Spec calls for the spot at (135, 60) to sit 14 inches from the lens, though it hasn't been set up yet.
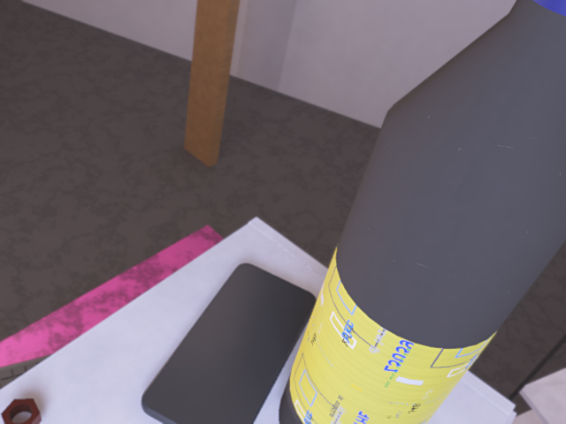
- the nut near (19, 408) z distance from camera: 14 inches
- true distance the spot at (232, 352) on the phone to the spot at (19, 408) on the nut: 5 inches
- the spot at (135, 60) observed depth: 121 inches
